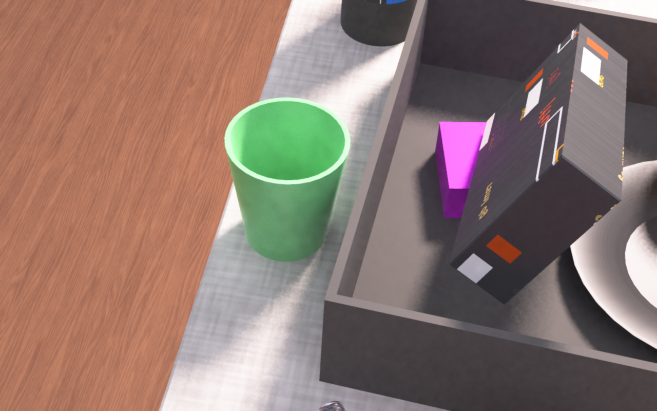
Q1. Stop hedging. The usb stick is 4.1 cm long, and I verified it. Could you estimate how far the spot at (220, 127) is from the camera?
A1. Roughly 206.7 cm.

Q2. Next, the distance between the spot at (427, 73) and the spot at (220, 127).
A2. Roughly 128.7 cm.

